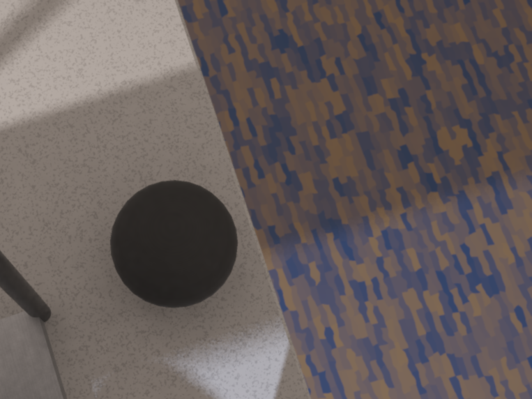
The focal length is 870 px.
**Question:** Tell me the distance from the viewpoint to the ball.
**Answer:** The depth of the ball is 42.3 centimeters.

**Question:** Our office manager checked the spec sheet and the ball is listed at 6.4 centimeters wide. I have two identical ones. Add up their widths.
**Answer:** It works out to 12.8 centimeters.

